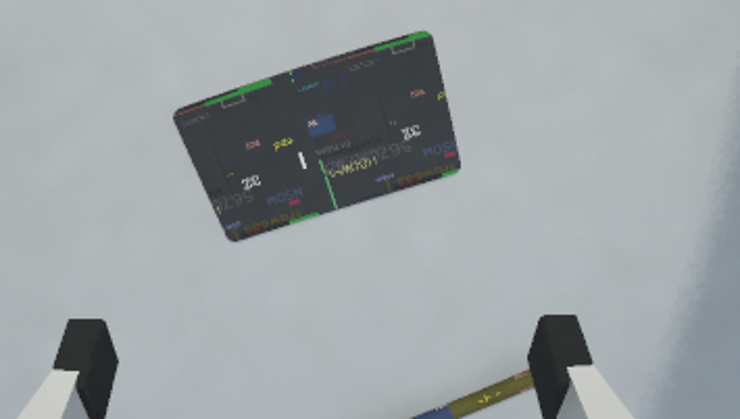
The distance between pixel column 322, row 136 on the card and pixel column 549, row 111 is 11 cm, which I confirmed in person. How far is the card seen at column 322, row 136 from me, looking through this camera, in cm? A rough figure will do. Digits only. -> 31
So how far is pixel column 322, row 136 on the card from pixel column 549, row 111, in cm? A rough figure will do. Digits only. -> 11
